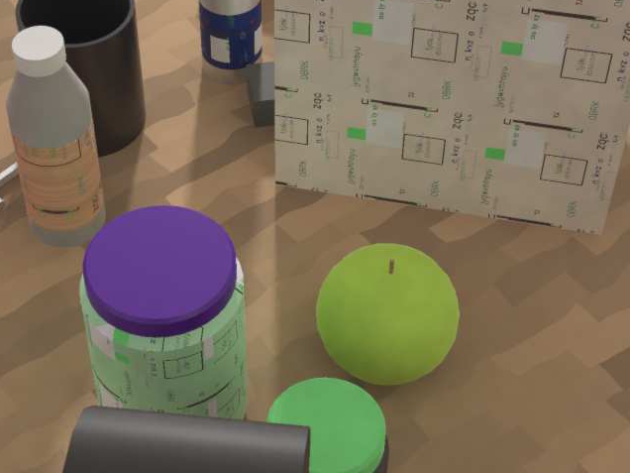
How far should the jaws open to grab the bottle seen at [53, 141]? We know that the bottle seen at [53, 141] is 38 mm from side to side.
38 mm.
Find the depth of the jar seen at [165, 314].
533 mm.
